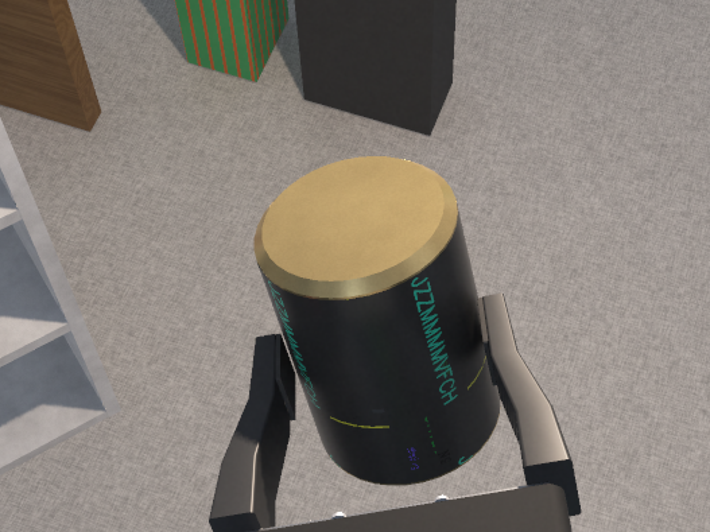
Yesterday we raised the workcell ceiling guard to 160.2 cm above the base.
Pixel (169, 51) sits 209.2 cm from the camera.
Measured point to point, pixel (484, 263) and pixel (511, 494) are 145.2 cm apart.
